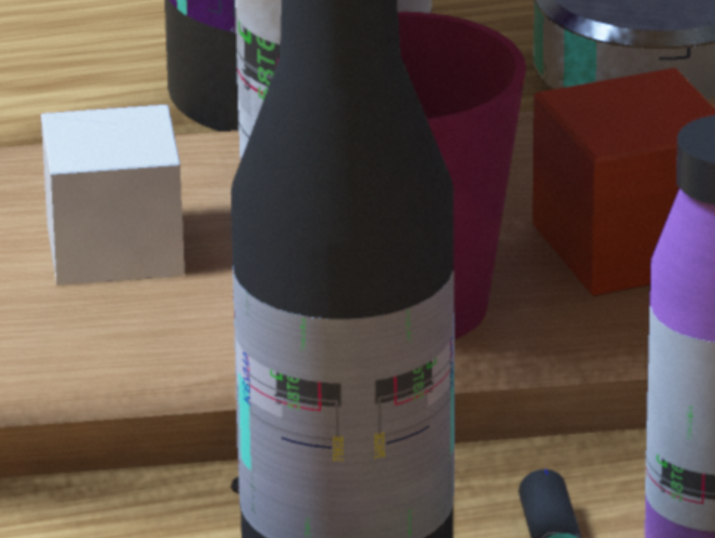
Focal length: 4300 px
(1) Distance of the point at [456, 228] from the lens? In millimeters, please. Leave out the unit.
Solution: 1296
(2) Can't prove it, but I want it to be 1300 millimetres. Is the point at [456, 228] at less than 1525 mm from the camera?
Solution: Yes
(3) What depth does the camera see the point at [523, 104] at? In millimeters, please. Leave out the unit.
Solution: 1498
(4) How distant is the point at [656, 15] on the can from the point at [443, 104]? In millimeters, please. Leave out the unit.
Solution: 163
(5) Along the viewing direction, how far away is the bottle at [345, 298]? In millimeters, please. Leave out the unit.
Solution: 1138
